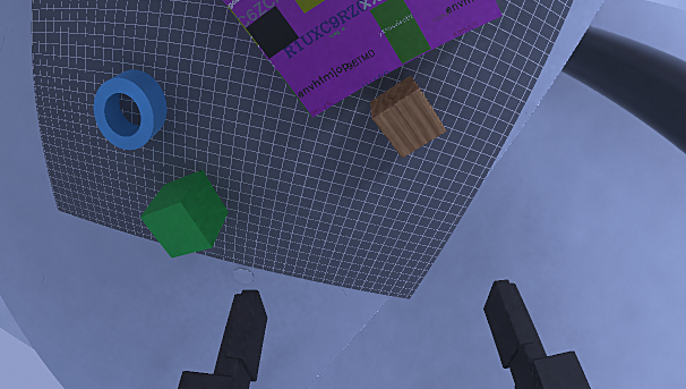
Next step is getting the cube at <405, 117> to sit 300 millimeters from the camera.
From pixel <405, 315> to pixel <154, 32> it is 916 millimeters.
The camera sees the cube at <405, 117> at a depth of 177 millimeters.
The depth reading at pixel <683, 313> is 239 millimeters.
